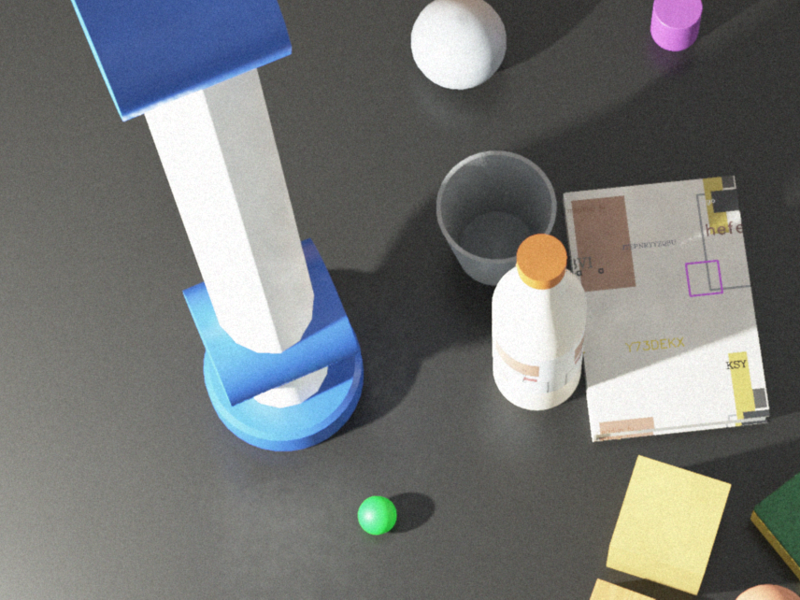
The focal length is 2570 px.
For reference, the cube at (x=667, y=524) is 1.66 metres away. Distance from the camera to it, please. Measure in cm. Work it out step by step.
Depth ≈ 166.0 cm (given)
So the depth is 166.0 cm.
